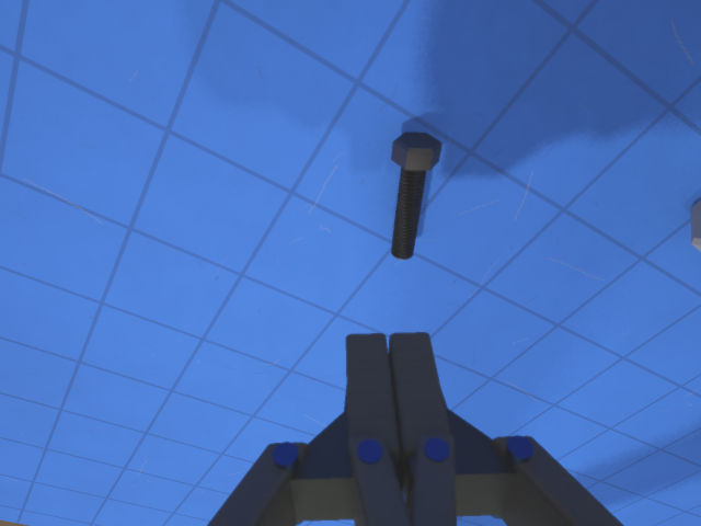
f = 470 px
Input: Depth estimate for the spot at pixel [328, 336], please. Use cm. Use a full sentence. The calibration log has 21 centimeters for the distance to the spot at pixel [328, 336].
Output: The z-distance from the camera to the spot at pixel [328, 336] is 21 centimeters.
